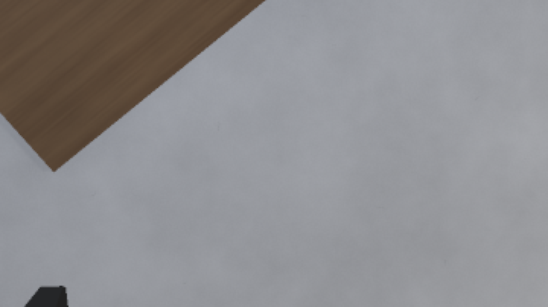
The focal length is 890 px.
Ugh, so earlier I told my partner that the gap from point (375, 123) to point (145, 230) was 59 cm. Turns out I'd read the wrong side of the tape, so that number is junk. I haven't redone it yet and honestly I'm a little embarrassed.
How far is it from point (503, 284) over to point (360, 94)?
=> 14.2 cm
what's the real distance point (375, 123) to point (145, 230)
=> 13.6 cm
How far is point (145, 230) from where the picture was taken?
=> 47.3 cm
